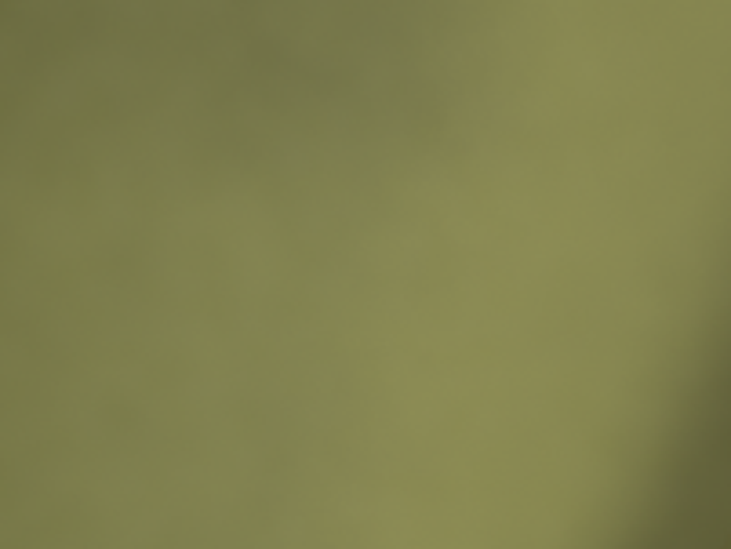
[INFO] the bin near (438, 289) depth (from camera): 230 mm
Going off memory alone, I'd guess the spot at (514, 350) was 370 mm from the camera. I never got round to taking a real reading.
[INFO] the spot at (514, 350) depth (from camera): 236 mm
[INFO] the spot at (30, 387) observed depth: 241 mm
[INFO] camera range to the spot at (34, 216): 223 mm
